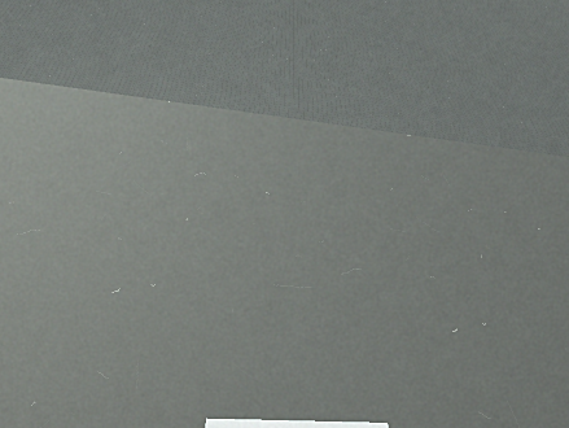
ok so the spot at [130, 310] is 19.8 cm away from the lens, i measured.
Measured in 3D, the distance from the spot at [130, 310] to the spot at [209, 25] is 180.6 cm.
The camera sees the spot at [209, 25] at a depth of 187.8 cm.
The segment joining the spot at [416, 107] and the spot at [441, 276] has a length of 154.1 cm.
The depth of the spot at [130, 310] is 19.8 cm.
